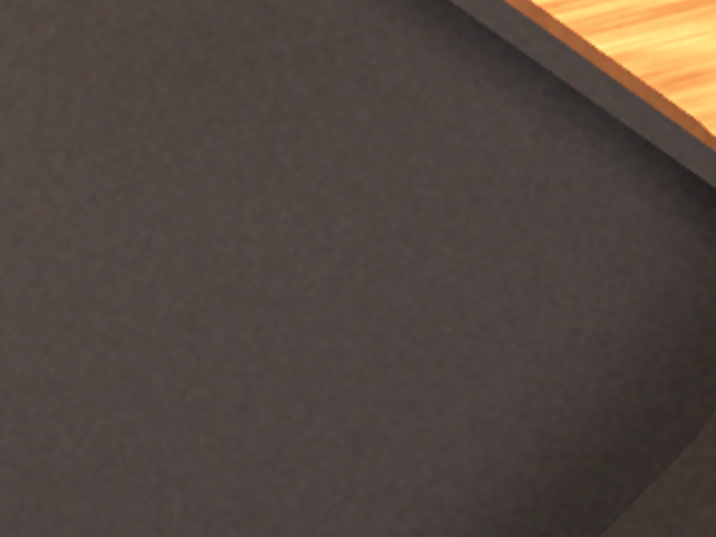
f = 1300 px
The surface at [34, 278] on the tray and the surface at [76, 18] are 5 cm apart.
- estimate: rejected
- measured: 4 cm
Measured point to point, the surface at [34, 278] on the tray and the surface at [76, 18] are 4 cm apart.
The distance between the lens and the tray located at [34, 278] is 19 cm.
